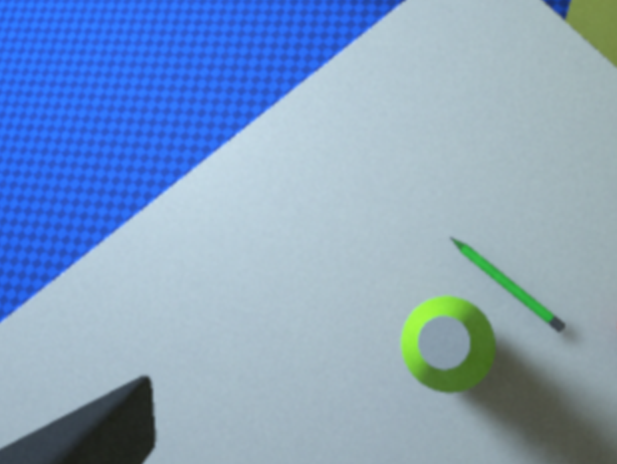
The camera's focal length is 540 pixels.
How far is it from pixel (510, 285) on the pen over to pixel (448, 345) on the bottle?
Approximately 18.8 cm.
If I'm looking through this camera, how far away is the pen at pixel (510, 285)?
Maybe 46.3 cm.
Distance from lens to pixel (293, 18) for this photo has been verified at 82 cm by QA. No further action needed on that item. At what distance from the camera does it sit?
Based on your figure, 82 cm.
